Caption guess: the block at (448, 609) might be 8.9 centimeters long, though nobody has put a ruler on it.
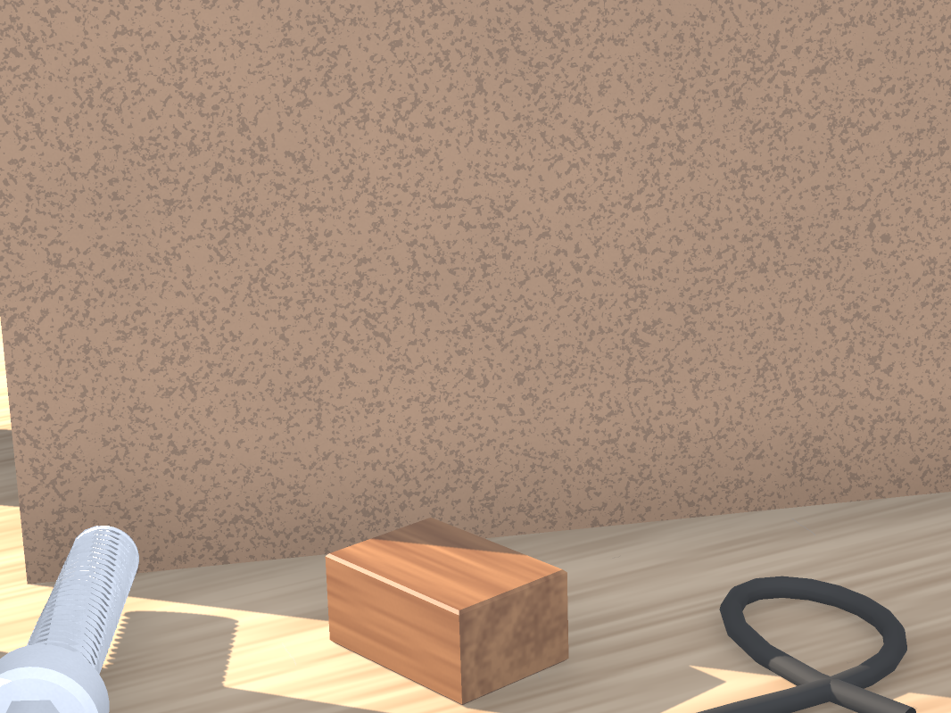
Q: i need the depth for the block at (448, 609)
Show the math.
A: True size ≈ 6.8 cm
Endpoints: (326, 563), (566, 658)
Size in pixels = sqrt((566 - 326)^2 + (658 - 563)^2) = 258 px
Focal length ≈ 2110 px
Distance = focal length * true size / size in pixels = 2110 * 6.8 / 258 = 55.6 cm
